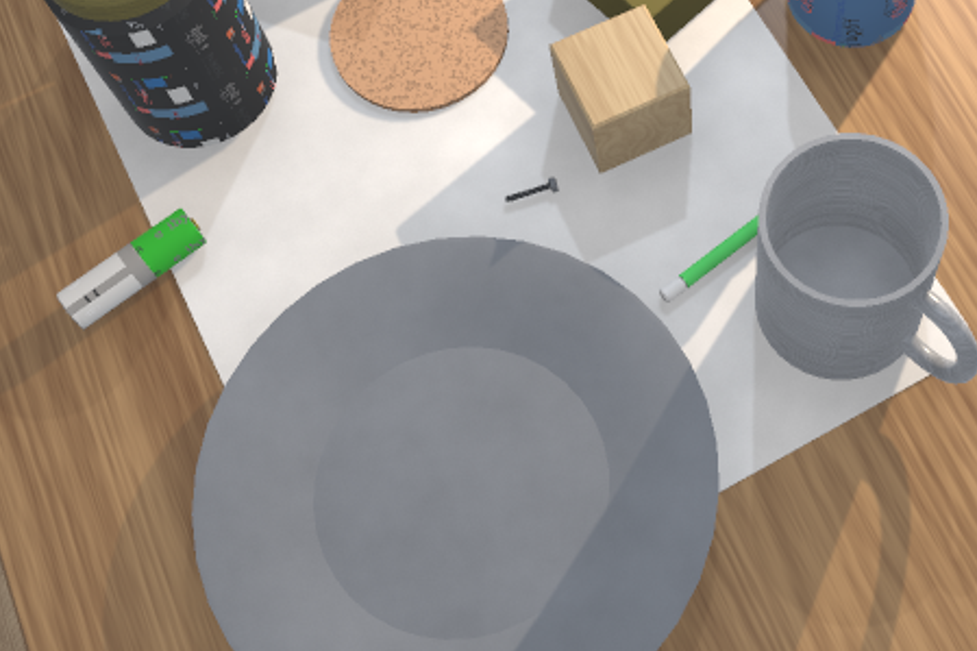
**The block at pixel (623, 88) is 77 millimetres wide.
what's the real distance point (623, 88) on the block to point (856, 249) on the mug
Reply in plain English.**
Straight line: 184 millimetres.

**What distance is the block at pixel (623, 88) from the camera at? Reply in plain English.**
Depth: 1016 millimetres.

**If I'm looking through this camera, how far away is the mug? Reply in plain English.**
1034 millimetres.

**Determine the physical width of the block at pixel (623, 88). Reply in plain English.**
77 millimetres

